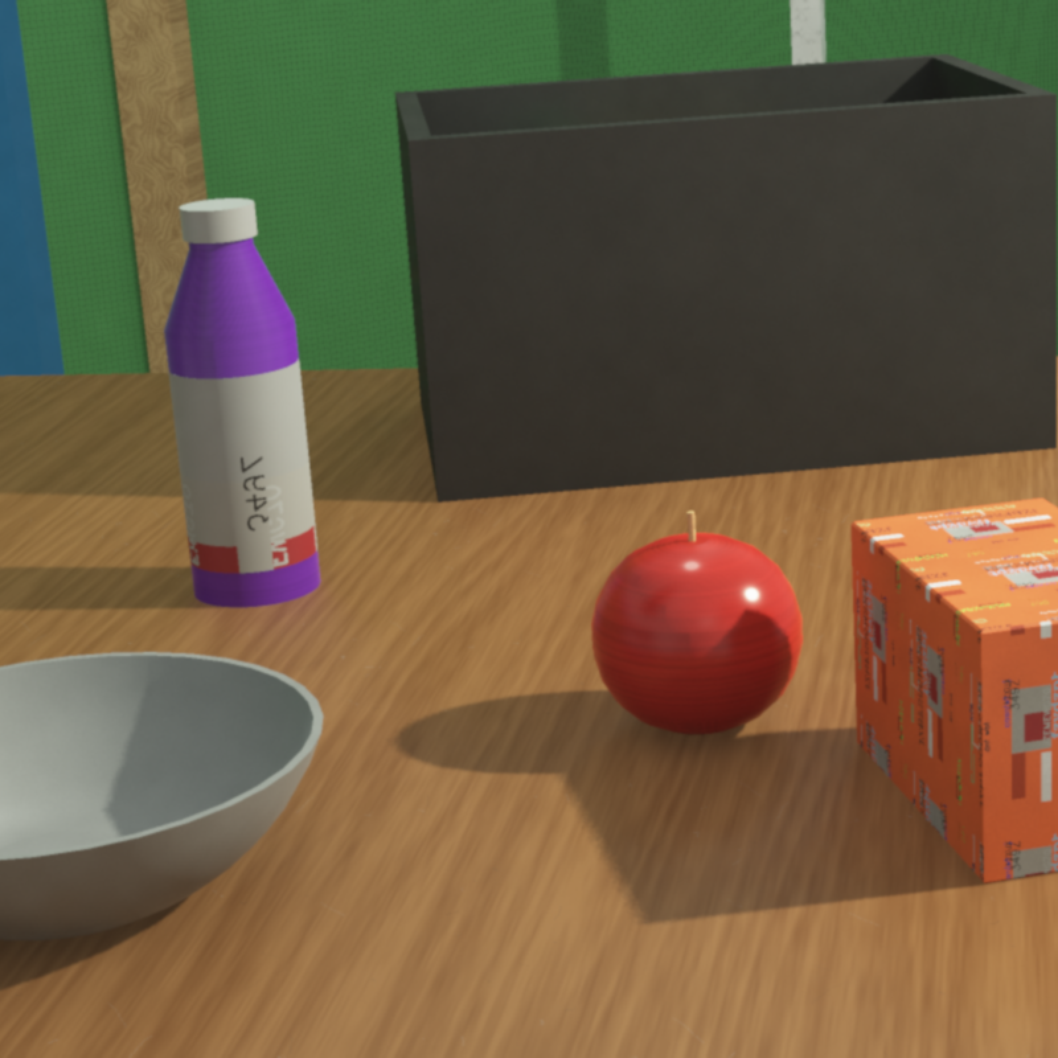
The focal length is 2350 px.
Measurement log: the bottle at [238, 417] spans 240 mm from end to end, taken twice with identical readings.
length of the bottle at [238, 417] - 240 mm
